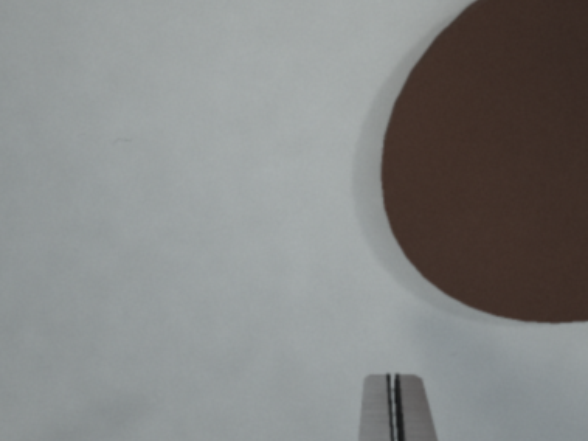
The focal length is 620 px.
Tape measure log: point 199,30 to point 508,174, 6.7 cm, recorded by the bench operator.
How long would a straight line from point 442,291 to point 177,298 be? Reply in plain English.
I get 6.7 cm.
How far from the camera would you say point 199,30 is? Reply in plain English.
The camera is 12 cm from point 199,30.
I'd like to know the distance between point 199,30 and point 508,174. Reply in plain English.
6.7 cm
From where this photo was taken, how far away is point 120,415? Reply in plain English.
Depth: 19.3 cm.
